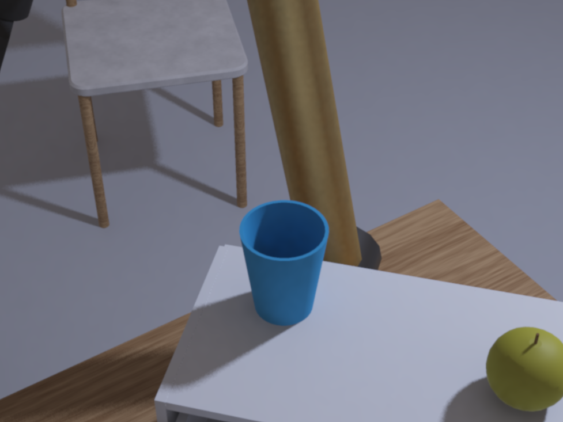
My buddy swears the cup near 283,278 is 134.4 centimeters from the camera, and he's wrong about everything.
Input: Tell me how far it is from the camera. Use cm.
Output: ~81.8 centimeters
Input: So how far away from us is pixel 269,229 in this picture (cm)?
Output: ~86.6 centimeters
